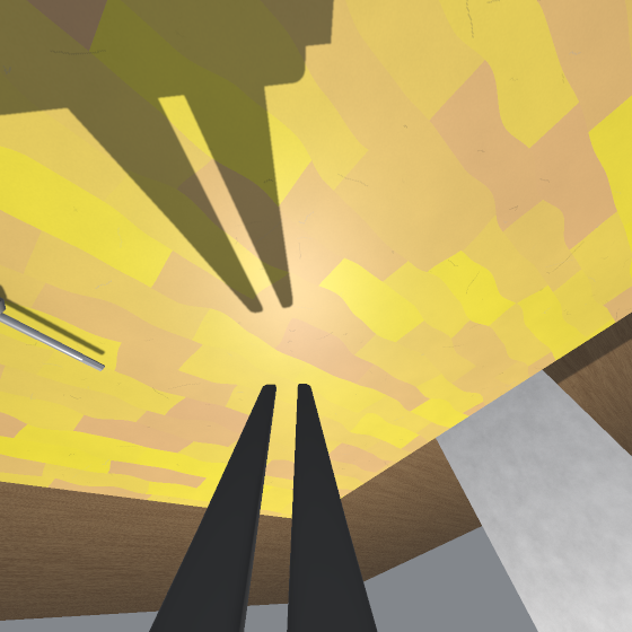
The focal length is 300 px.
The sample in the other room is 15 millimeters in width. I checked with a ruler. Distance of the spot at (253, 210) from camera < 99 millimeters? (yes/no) No
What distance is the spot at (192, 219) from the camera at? 120 millimeters
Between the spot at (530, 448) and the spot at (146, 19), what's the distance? 1508 millimeters
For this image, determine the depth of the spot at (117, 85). 92 millimeters
